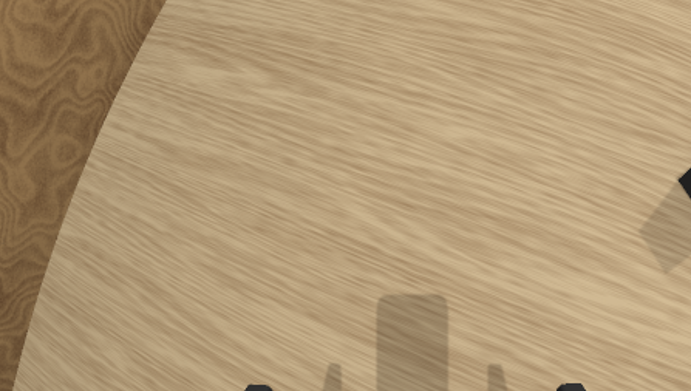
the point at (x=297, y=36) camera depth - 37 centimetres
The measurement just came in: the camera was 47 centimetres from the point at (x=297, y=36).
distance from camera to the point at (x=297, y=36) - 47 centimetres
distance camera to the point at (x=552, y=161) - 38 centimetres
